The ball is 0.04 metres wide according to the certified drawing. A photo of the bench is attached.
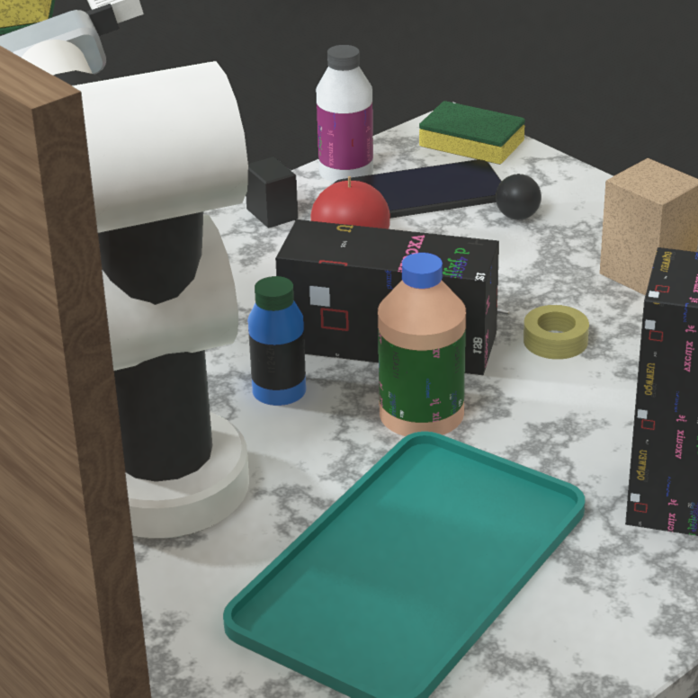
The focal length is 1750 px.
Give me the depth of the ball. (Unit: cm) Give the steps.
Real size ~ 4.0 cm (as stated)
Edges: (502, 212), (534, 181)
Apparent size = sqrt((534 - 502)**2 + (212 - 181)**2) = 45 px
Depth = focal length * real size / apparent size = 1750 * 4.0 / 45 = 155.6 cm
